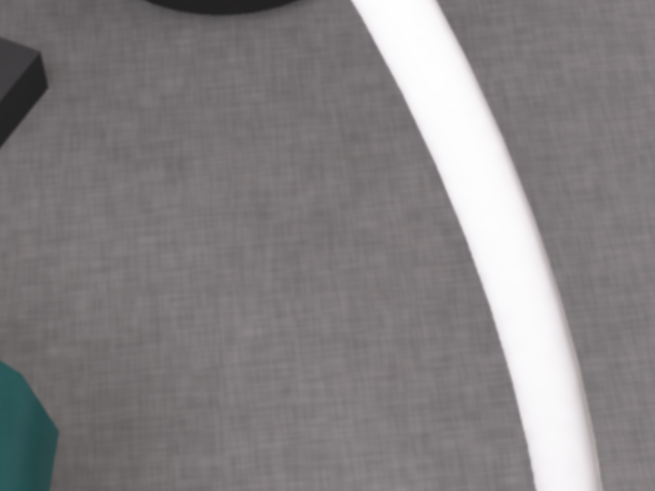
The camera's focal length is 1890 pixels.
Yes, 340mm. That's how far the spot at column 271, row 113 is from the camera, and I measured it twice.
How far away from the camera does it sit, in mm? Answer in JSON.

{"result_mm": 340}

